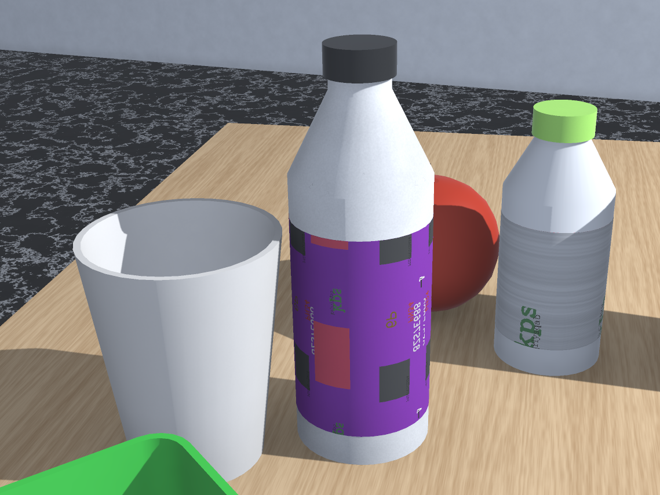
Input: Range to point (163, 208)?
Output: Approx. 43.3 cm.
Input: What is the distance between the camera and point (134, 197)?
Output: Approx. 278.6 cm.
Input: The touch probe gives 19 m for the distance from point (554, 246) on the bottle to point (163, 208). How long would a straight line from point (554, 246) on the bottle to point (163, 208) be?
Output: It looks closer to 18.7 cm, so I'd double-check that 19 m.
